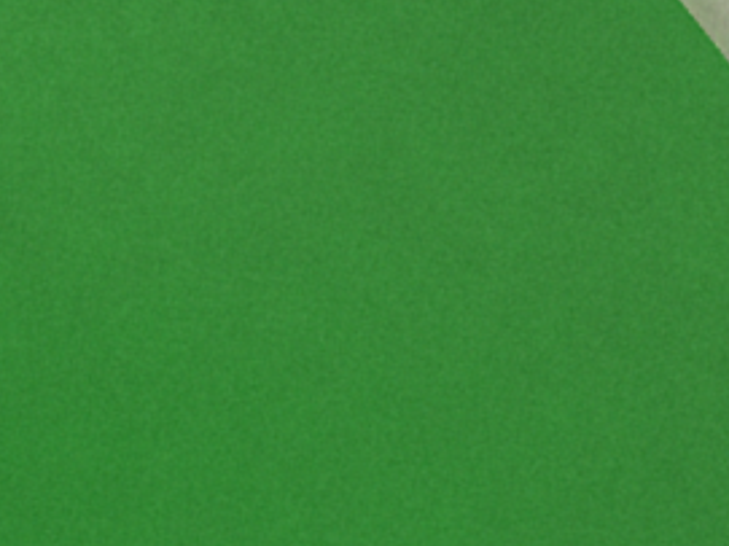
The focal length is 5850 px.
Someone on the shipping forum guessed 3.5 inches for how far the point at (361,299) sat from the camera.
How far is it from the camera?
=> 36.4 inches
